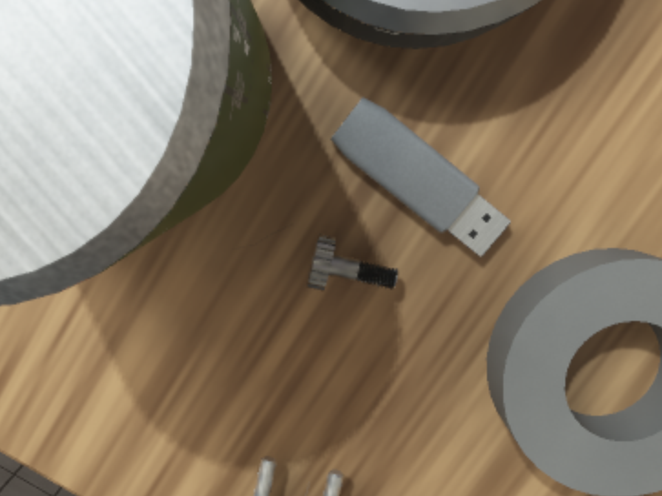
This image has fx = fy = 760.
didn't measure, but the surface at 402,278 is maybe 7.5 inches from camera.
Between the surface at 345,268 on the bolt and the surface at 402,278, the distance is 0.8 inches.
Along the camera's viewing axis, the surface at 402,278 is 8.3 inches out.
